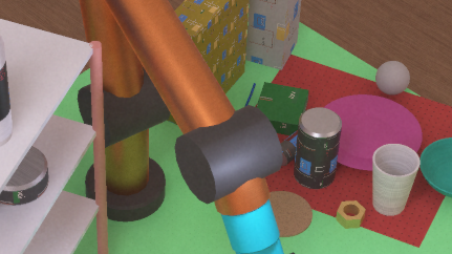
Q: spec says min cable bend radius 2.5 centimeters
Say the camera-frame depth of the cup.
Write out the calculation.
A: Actual span ≈ 10.9 cm
Opposite edges: (395, 144), (395, 214)
Span in pixels = 214 - 144 = 70 px
Focal length ≈ 1450 px
Depth = focal length × actual span / span in pixels = 1450 × 10.9 / 70 = 225.8 cm
